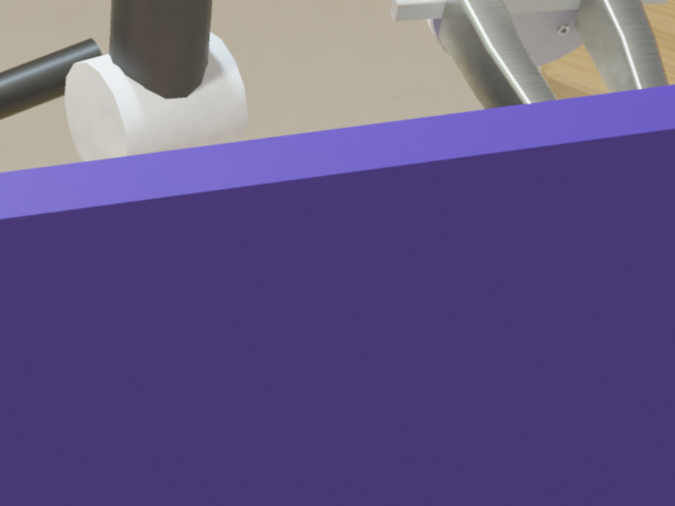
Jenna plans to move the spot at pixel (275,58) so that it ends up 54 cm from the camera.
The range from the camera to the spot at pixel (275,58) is 345.2 cm.
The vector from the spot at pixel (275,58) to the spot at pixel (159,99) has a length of 212.1 cm.
